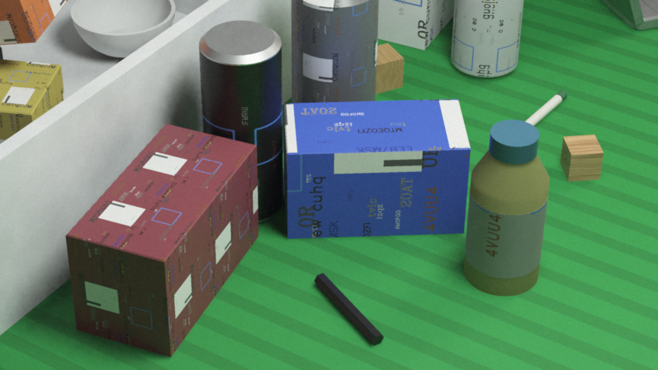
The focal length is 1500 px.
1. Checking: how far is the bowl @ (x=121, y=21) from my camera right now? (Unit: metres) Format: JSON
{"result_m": 1.225}
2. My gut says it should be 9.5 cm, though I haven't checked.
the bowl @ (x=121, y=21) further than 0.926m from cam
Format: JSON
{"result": true}
